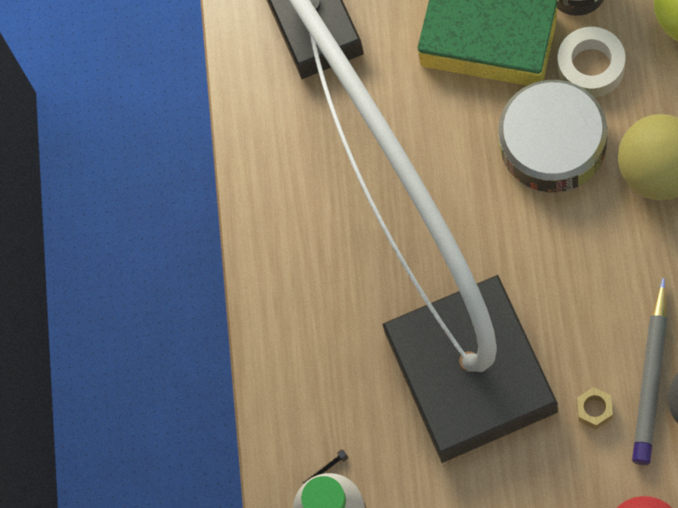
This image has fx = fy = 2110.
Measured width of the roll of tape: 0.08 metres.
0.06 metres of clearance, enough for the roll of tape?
no

